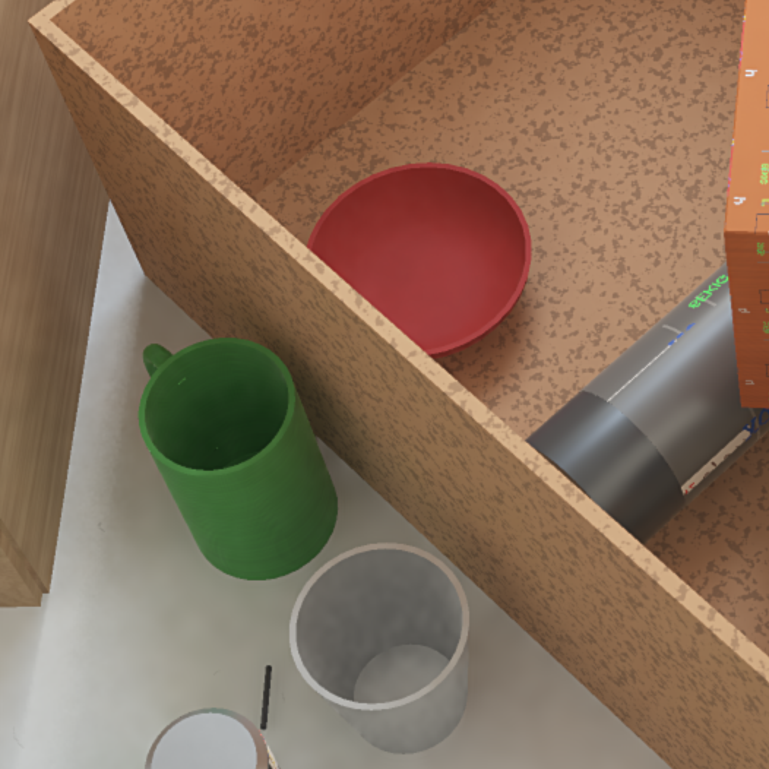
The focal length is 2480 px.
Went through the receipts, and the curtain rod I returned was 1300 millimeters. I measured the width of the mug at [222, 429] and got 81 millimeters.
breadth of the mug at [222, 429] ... 81 millimeters
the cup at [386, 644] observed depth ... 1359 millimeters
